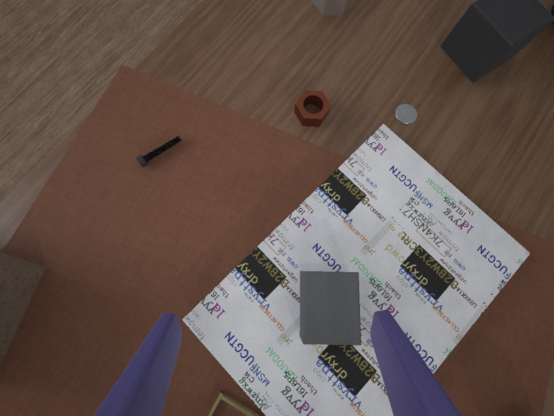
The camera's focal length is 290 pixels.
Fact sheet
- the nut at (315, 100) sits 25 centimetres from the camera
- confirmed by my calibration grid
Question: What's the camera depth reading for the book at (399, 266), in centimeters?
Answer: 21.2 centimetres

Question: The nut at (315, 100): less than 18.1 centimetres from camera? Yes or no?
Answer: no

